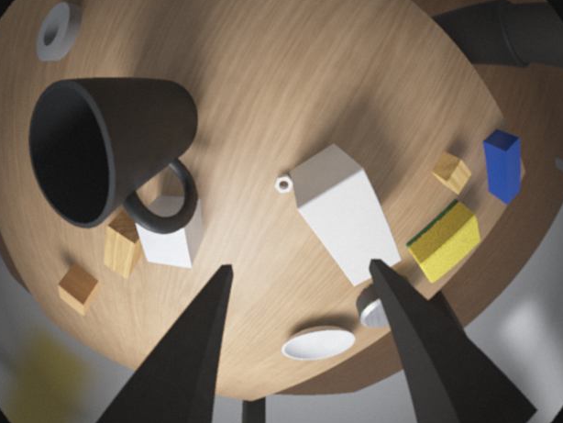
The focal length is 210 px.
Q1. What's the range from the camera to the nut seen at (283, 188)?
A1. 17.6 centimetres

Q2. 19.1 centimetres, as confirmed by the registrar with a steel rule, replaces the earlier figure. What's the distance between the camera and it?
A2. 19.1 centimetres

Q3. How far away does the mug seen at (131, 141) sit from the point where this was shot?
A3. 7.5 centimetres

